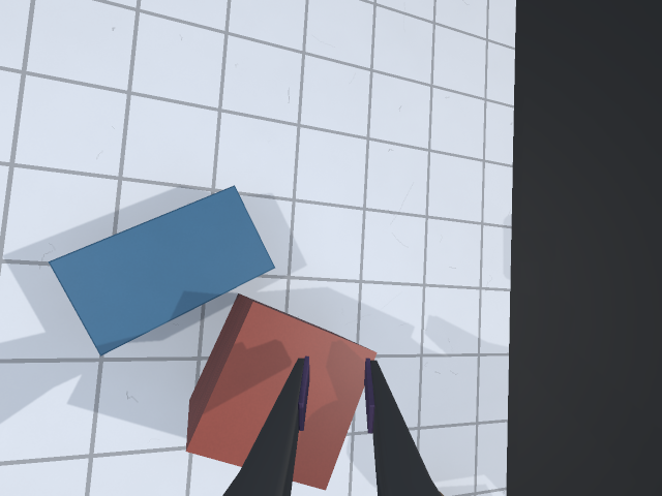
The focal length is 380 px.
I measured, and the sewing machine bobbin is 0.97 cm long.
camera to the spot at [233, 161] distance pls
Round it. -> It's 21 cm away.
